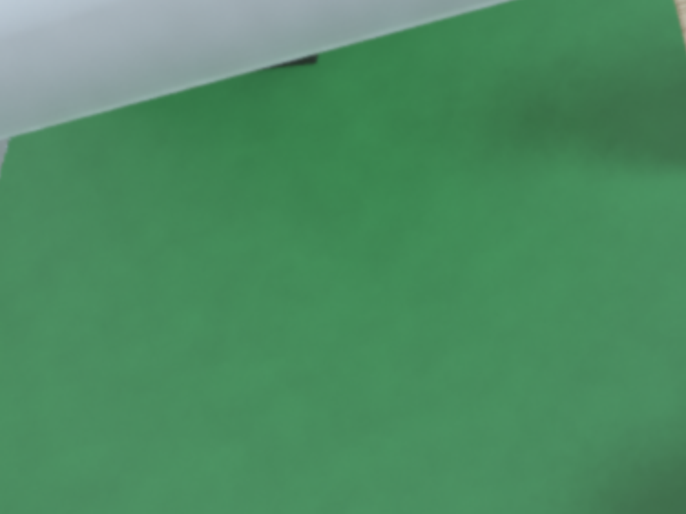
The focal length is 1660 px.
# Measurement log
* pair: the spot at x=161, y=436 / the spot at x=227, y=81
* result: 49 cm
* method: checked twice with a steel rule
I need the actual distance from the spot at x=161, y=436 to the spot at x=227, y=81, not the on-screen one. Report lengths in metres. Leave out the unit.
0.49

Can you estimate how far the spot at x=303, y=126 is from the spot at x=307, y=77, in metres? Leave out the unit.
0.076

